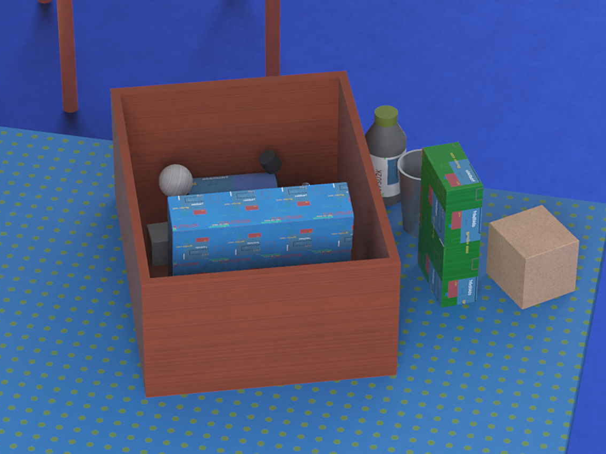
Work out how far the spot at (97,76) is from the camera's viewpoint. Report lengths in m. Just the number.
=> 5
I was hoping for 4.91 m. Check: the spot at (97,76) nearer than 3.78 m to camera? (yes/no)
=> No.
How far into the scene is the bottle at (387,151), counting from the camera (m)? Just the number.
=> 3.39
